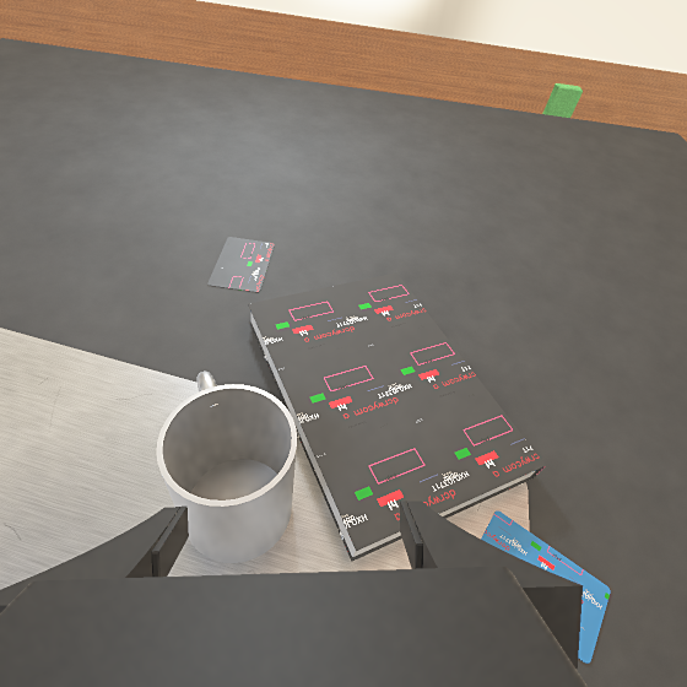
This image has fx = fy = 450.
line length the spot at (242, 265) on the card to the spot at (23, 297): 20.4 centimetres.
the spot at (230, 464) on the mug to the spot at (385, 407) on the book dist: 12.6 centimetres.
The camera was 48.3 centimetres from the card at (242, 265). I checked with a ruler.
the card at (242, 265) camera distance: 48.3 centimetres.
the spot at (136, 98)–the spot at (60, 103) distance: 11.1 centimetres.
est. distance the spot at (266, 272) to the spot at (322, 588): 42.3 centimetres.
